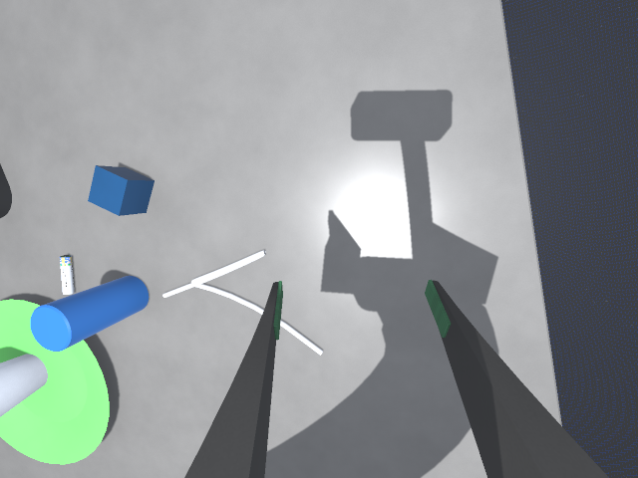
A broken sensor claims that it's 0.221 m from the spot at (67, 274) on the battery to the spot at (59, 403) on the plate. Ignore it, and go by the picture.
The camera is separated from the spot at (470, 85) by 0.245 m.
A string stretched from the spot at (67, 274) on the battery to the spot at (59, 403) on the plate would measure 0.179 m.
